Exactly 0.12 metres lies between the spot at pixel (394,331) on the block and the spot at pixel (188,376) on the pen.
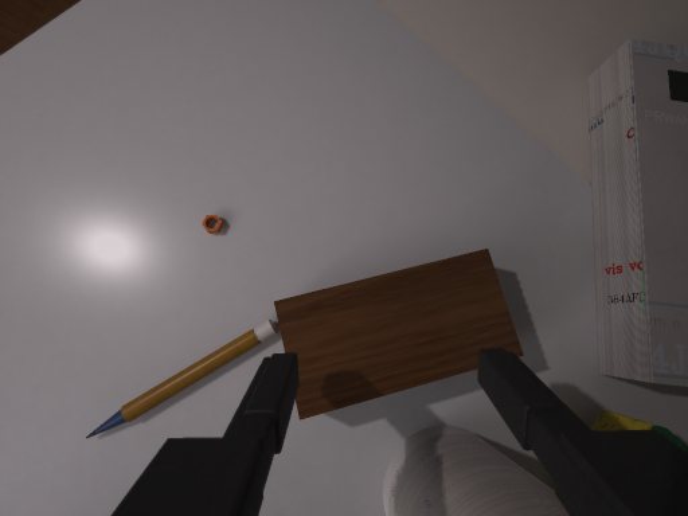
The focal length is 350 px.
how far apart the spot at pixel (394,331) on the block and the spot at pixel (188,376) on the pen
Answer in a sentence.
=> The stated value is 0.12 metres.
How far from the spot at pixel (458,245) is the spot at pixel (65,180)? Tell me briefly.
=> Straight line: 0.263 metres.
